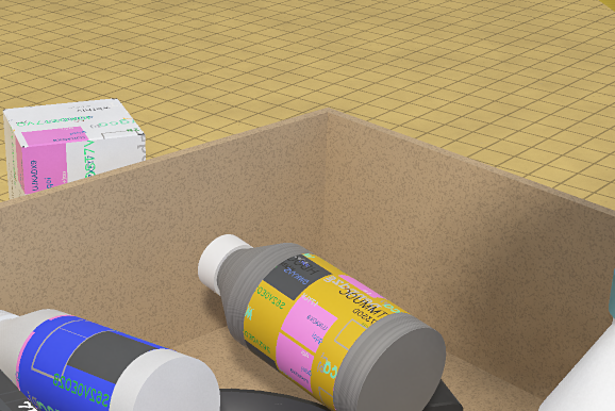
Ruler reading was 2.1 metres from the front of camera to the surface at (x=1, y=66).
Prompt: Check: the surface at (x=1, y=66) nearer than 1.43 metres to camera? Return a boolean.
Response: false

